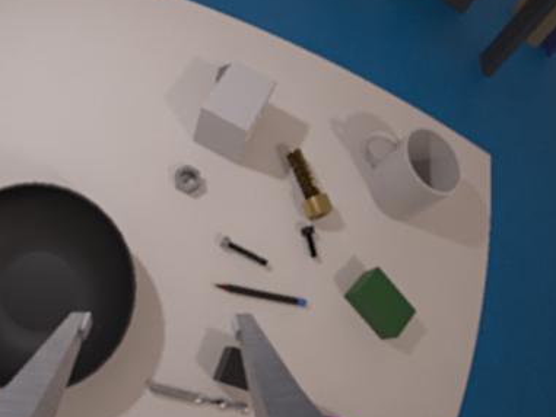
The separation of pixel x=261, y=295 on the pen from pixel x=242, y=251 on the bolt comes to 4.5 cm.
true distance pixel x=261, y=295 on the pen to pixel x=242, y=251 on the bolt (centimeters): 4.5
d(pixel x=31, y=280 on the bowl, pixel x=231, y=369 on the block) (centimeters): 19.1
